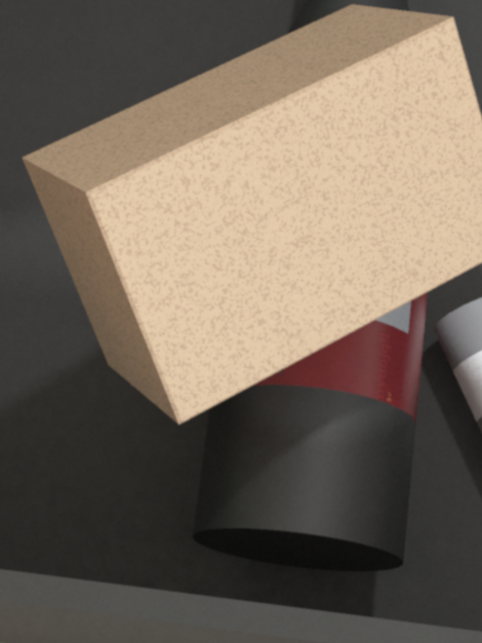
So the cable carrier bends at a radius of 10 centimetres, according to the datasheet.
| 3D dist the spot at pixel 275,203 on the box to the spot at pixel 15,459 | 15.1 centimetres. |
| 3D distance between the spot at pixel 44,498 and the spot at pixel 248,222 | 14.6 centimetres. |
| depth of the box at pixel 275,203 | 34.7 centimetres. |
